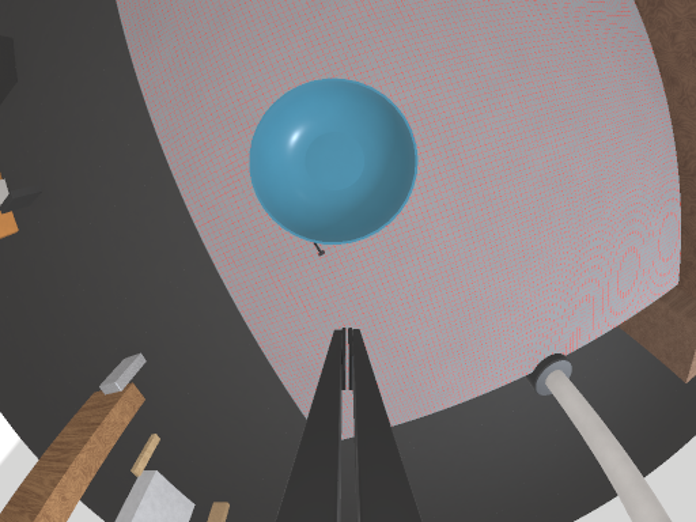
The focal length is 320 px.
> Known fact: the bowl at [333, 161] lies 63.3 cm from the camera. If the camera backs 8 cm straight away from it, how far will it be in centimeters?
71.3 cm
